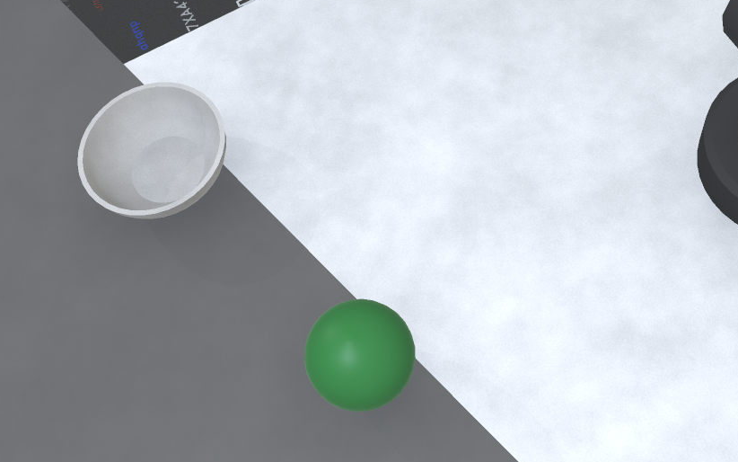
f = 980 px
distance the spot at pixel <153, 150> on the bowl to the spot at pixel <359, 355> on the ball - 210 millimetres.
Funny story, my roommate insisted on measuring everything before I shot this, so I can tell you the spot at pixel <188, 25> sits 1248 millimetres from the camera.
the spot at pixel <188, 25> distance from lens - 1248 millimetres.
